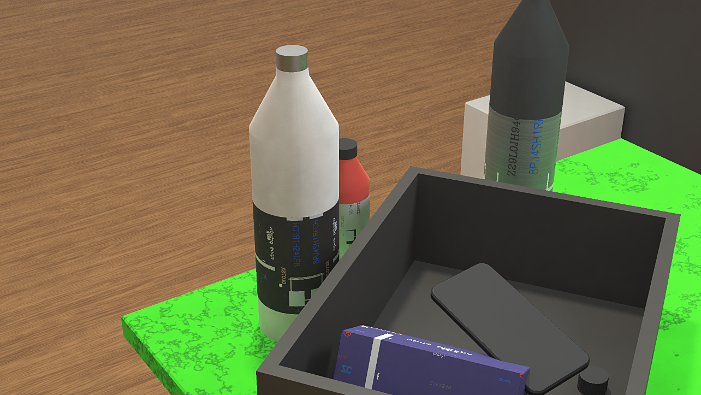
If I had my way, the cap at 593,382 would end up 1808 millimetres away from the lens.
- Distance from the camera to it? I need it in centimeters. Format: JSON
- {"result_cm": 95.1}
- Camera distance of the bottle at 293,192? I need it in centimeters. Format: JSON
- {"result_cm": 94.4}
